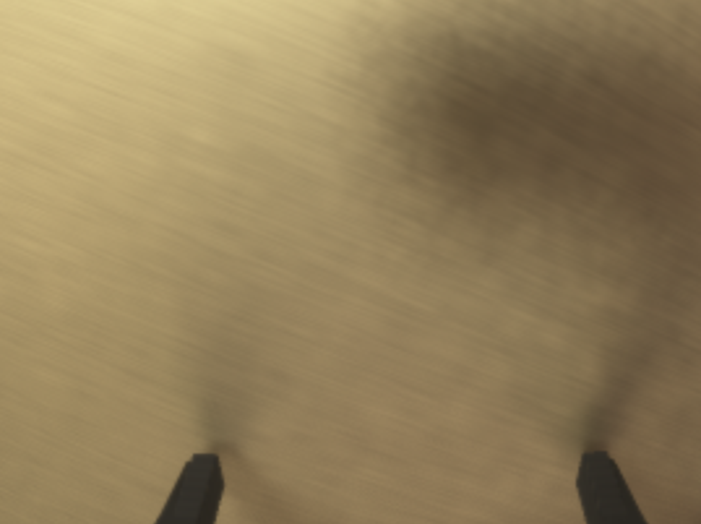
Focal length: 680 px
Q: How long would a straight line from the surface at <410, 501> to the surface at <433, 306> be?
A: ~55 millimetres
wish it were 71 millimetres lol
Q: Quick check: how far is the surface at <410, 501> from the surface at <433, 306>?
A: ~55 millimetres
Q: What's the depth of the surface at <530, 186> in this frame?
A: ~117 millimetres
